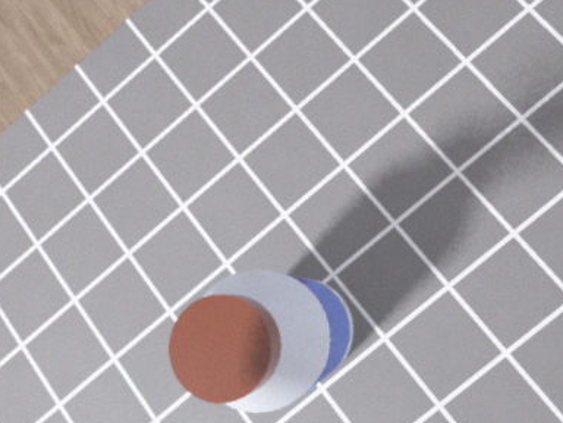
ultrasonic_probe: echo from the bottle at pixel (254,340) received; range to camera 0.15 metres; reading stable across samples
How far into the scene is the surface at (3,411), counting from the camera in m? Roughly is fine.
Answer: approx. 0.29 metres
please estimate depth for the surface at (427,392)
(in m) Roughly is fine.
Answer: approx. 0.25 metres
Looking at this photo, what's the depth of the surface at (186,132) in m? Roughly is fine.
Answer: approx. 0.29 metres
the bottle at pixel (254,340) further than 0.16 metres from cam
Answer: no
